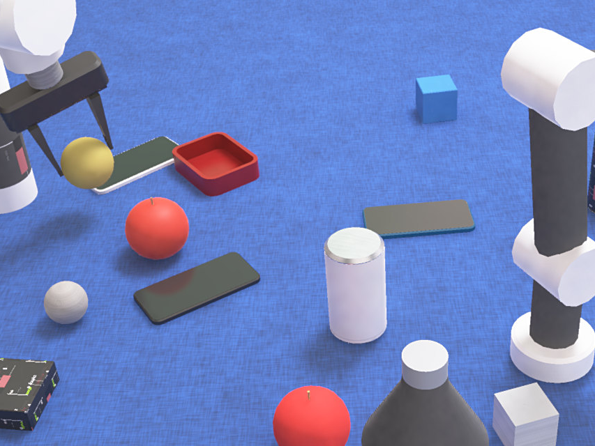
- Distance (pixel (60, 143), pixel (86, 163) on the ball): 29.1 cm
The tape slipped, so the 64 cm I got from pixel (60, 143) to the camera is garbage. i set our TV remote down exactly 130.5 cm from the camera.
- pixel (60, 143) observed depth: 154 cm
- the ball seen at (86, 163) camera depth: 127.1 cm
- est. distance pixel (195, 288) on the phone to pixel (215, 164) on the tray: 30.4 cm
